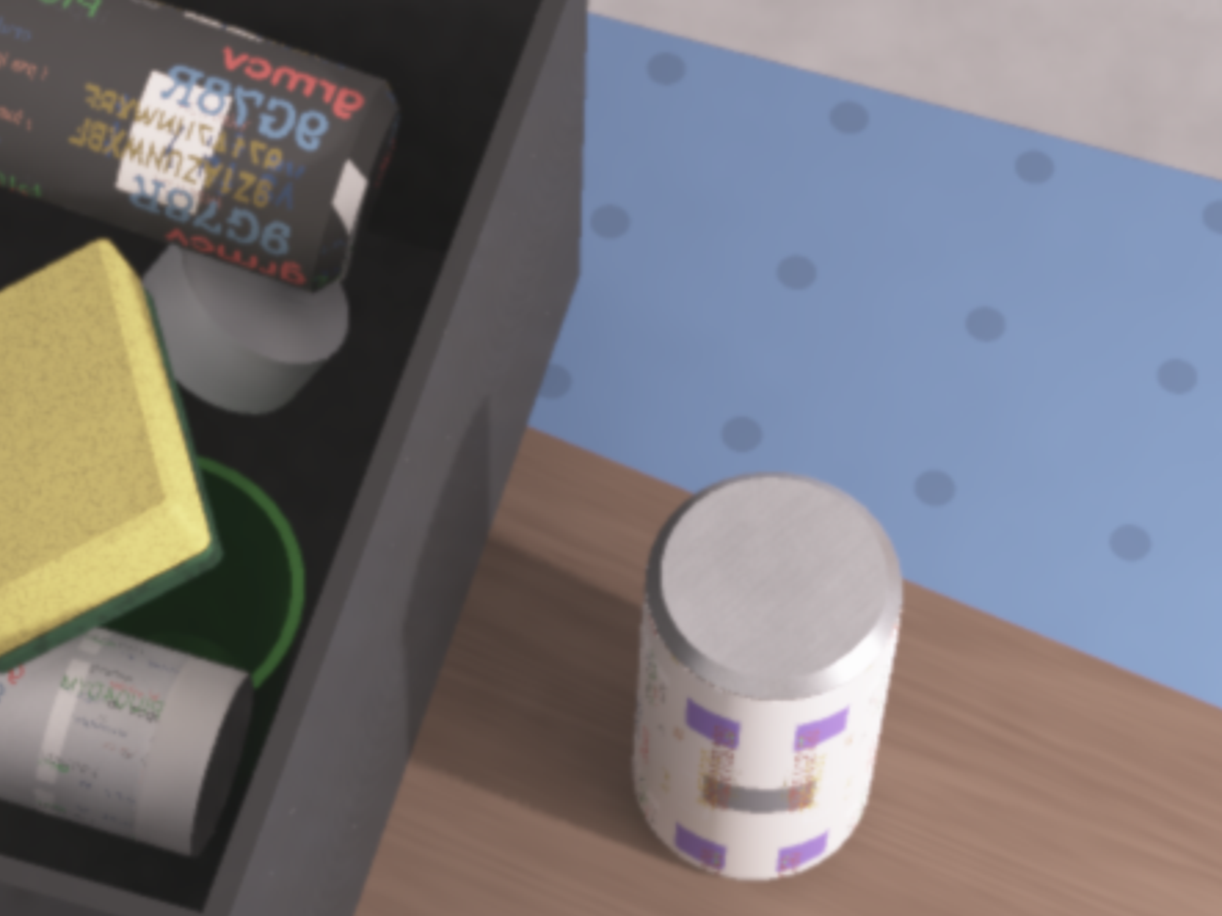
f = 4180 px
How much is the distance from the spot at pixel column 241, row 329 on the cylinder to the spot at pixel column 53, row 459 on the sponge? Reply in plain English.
The Euclidean distance from the spot at pixel column 241, row 329 on the cylinder to the spot at pixel column 53, row 459 on the sponge measures 103 millimetres.

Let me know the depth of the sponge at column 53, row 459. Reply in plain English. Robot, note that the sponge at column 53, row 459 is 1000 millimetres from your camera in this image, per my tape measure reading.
Relative to the camera, the sponge at column 53, row 459 sits at a depth of 1000 millimetres.

